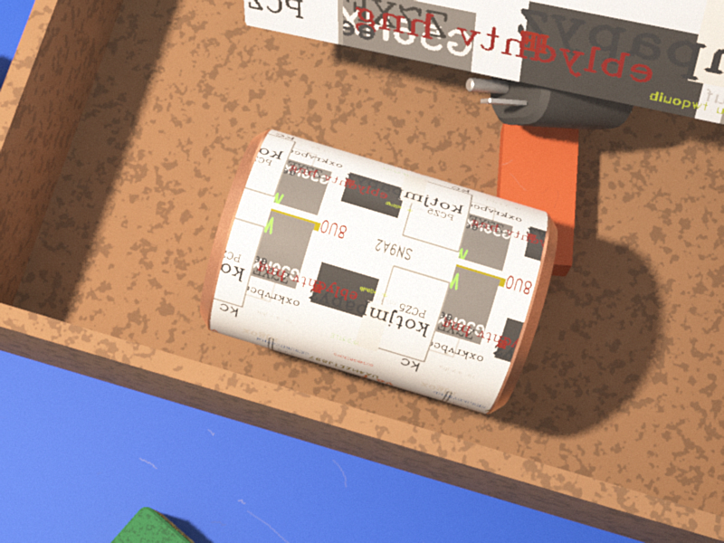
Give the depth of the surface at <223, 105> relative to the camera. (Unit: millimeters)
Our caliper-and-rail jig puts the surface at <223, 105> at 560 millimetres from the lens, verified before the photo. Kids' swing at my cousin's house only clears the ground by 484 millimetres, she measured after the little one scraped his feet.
560 millimetres

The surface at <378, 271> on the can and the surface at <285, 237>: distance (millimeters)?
32 millimetres

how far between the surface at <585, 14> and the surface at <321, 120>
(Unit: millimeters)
137 millimetres

